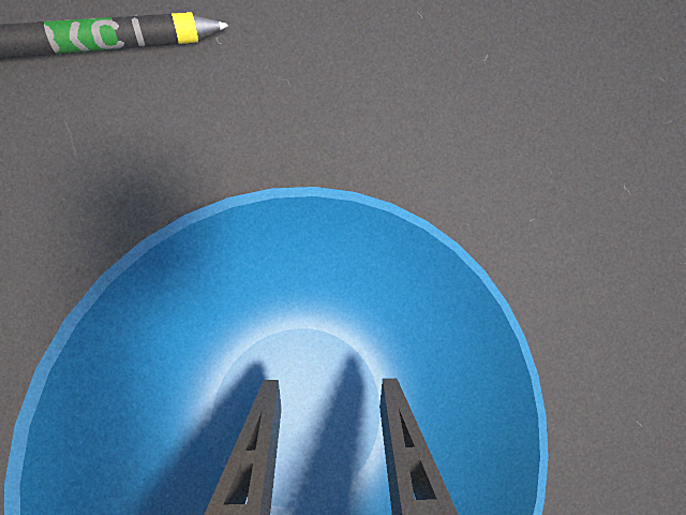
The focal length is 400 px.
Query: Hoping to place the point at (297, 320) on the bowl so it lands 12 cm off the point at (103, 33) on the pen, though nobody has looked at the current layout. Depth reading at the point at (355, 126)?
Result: It's 17.7 cm away.
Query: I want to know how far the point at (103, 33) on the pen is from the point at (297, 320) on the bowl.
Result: It's about 12.6 cm.
